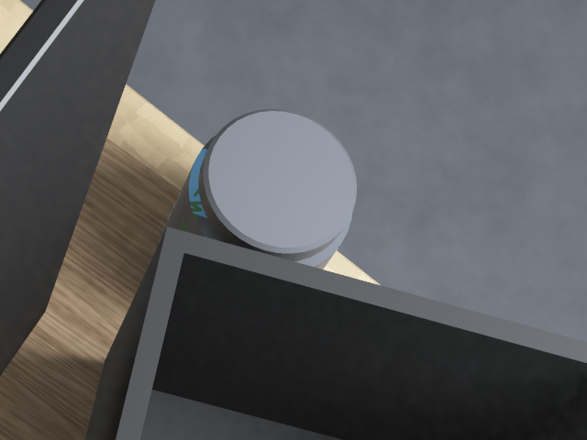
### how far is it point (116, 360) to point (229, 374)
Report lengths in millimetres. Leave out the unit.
61

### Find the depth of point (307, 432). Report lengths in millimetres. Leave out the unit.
942

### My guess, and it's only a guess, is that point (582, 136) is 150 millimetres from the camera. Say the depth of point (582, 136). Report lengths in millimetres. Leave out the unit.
1911

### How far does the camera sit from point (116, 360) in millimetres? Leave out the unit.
859

